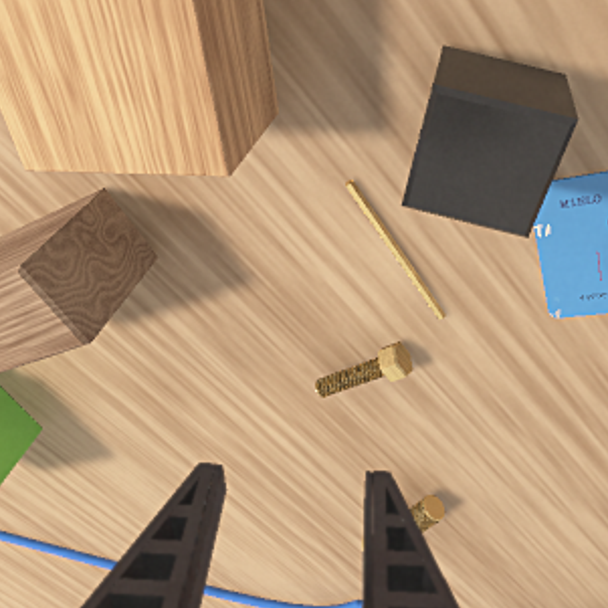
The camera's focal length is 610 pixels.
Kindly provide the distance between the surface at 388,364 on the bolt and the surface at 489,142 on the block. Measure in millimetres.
107
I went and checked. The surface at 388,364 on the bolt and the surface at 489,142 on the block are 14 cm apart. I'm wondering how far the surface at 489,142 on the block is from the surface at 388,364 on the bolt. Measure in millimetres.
140
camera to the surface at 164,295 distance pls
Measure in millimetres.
329
